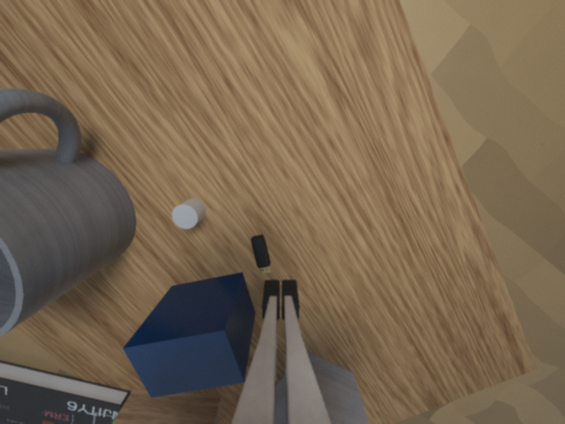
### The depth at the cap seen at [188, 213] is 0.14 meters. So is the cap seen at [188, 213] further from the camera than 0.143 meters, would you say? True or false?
false

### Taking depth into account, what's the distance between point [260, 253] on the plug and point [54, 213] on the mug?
approximately 0.113 meters

